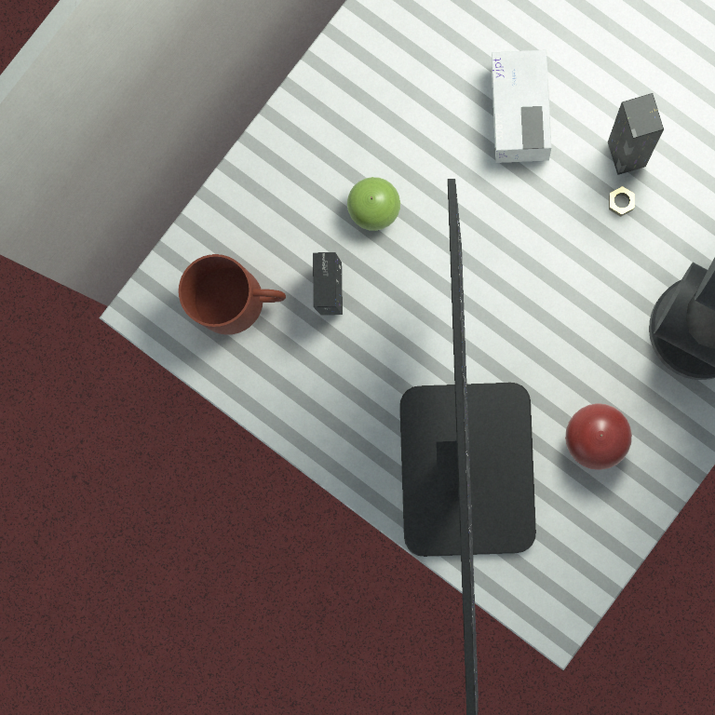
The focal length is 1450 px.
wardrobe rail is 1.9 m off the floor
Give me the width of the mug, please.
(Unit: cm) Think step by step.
Distance ≈ 184.5 cm
Opposite edges: (184, 270), (256, 318)
Apparent size = √((256 - 184)² + (318 - 270)²) = 87 px
Physical size = distance × apparent size / focal length = 184.5 × 87 / 1450 = 11.1 cm
